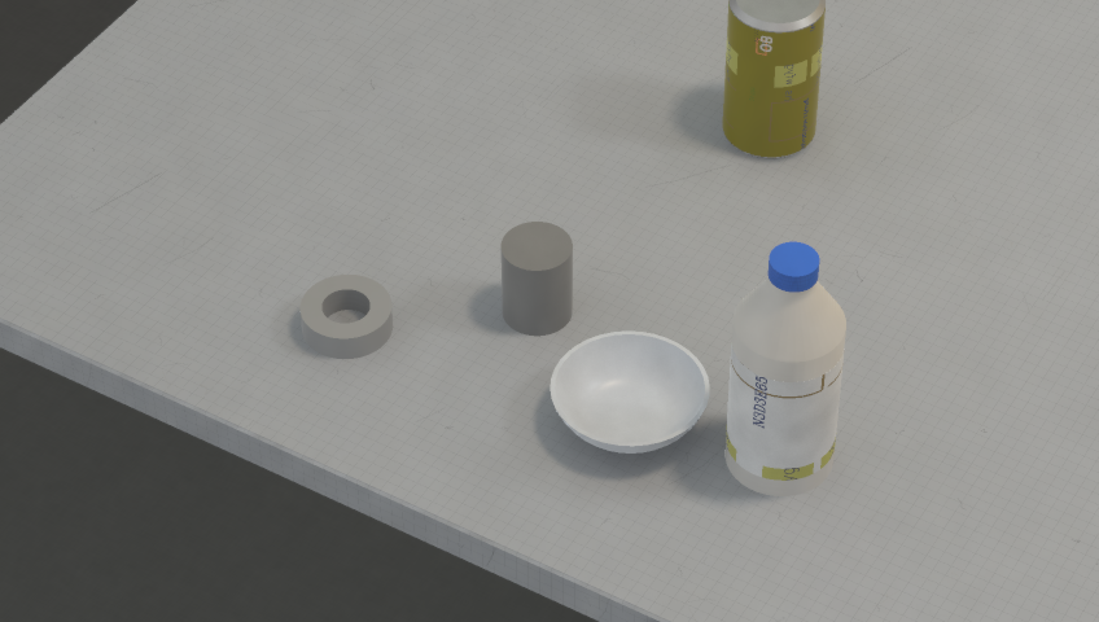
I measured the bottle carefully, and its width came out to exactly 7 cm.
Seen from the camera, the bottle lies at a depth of 183 cm.
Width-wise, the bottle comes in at 7 cm.
